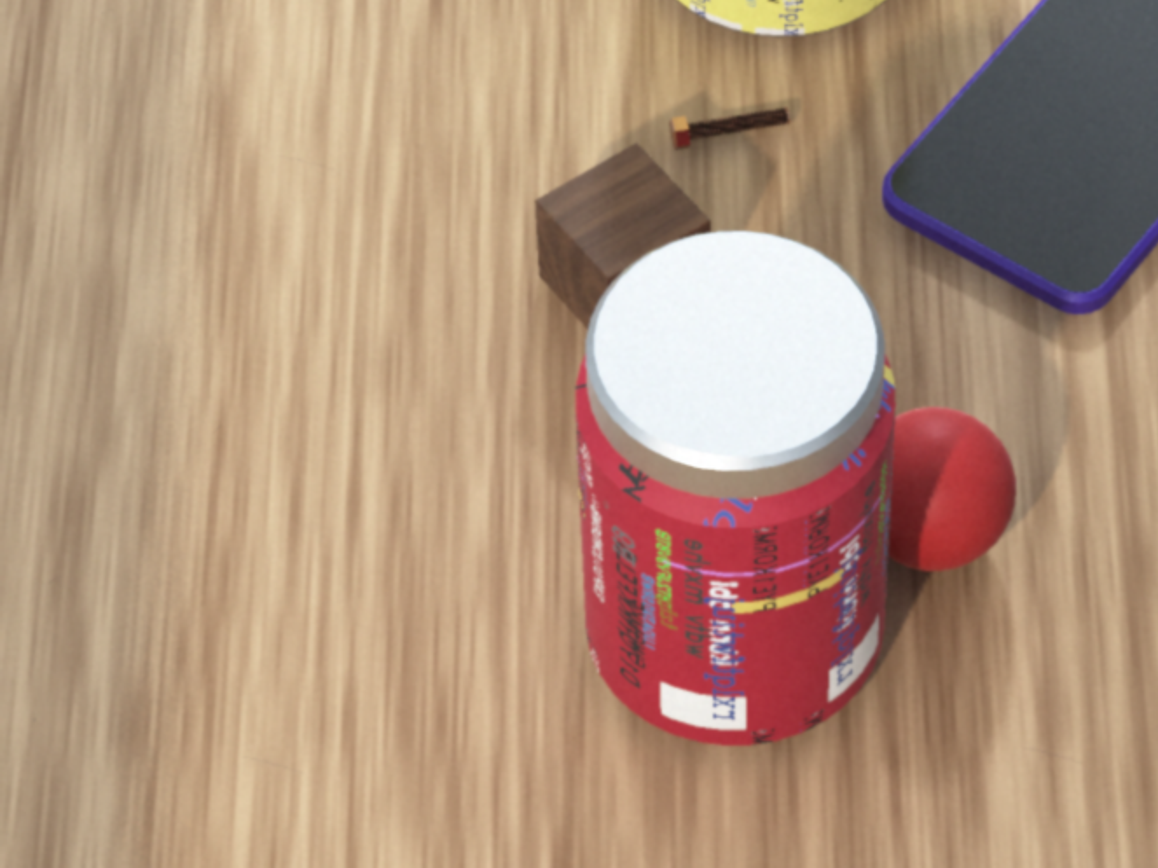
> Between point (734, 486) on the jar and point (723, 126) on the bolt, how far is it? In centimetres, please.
21.5 centimetres
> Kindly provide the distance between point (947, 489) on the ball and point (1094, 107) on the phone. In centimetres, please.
15.2 centimetres
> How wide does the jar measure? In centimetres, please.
7 centimetres
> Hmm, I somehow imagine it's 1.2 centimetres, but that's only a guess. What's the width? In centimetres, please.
7 centimetres
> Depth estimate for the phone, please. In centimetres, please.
117.6 centimetres
